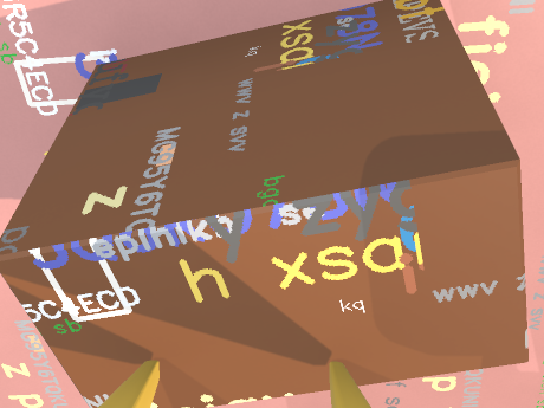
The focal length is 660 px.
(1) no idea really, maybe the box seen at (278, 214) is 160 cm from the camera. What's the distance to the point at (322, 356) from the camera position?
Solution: 13.8 cm.
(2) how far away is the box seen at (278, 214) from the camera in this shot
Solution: 11.6 cm.
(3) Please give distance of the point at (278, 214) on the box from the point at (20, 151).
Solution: 12.5 cm.
